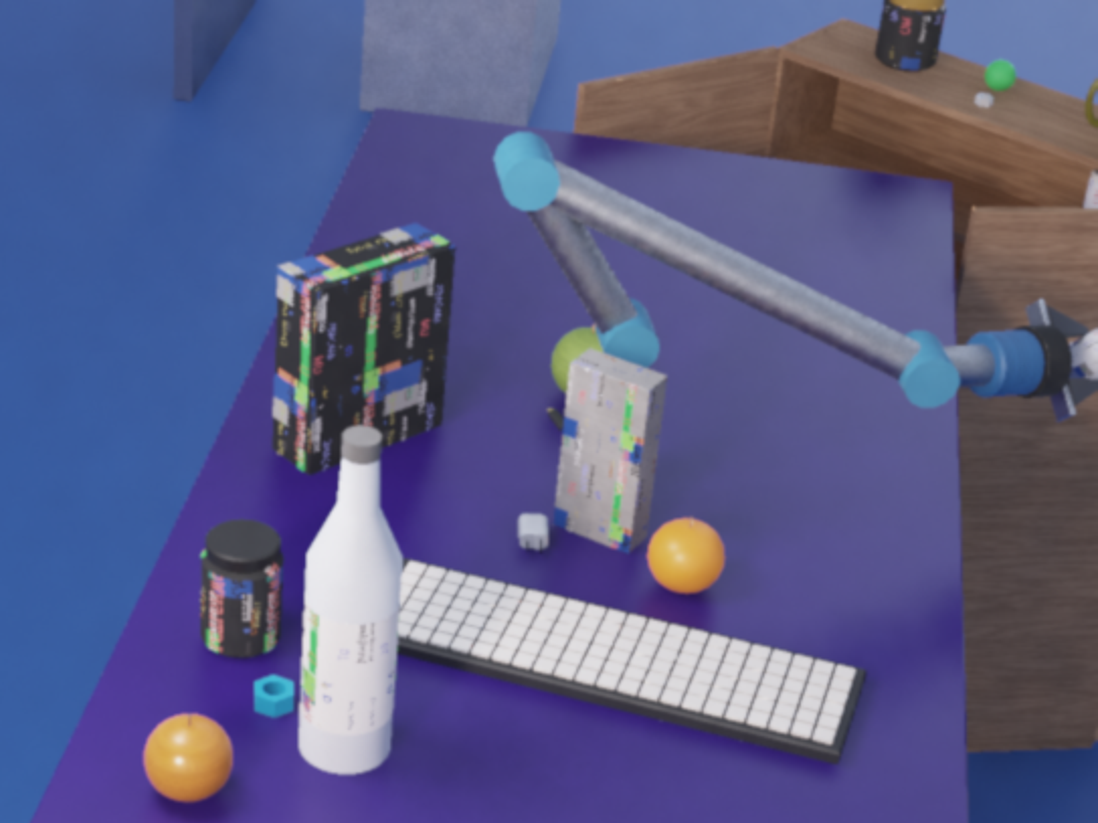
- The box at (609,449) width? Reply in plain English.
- In reality, the box at (609,449) is 0.3 feet wide.
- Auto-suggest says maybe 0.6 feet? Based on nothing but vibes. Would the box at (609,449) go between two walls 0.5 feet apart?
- yes
